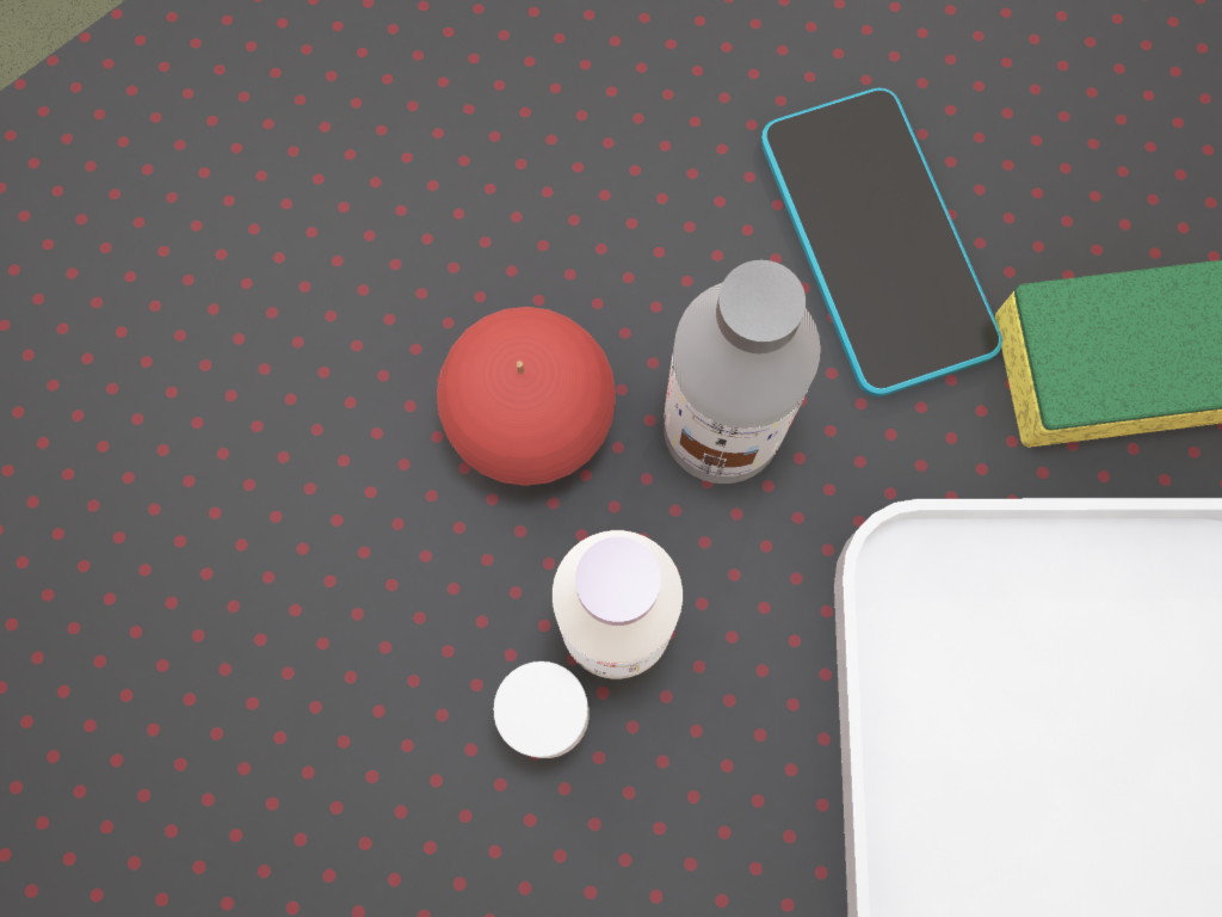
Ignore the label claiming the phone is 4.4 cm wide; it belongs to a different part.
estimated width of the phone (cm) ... 7.2
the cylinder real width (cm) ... 3.8
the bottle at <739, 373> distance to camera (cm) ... 46.8
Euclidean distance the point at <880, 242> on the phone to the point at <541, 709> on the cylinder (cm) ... 27.3
